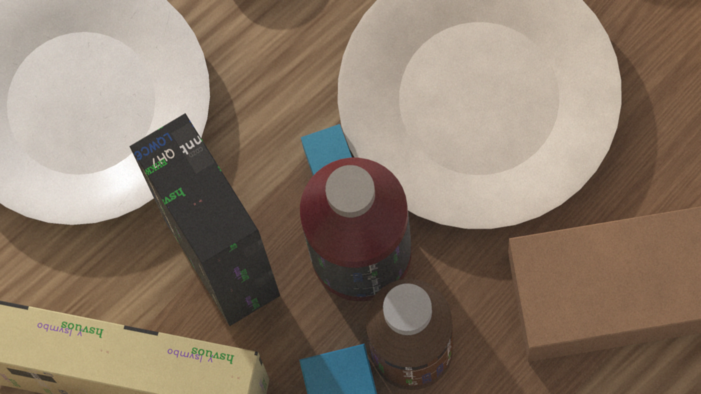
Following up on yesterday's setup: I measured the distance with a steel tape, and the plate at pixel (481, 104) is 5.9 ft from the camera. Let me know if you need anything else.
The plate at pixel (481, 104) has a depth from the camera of 5.9 ft.
